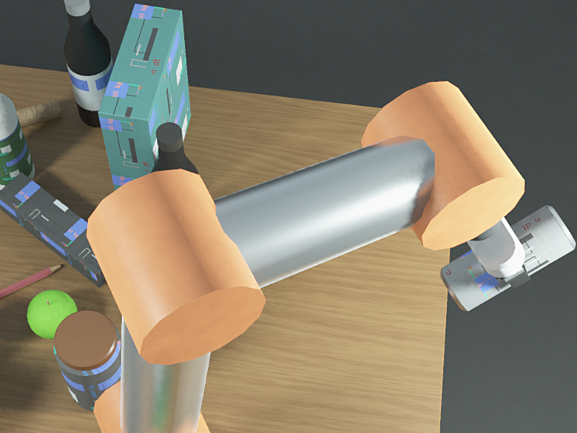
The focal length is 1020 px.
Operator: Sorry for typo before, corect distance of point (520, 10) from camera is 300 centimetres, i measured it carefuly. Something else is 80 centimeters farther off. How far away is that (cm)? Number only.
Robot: 380
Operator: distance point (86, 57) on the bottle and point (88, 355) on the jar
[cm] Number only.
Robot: 50.6
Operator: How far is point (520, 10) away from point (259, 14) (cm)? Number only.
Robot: 75.3
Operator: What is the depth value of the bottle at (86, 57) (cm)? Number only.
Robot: 160.9
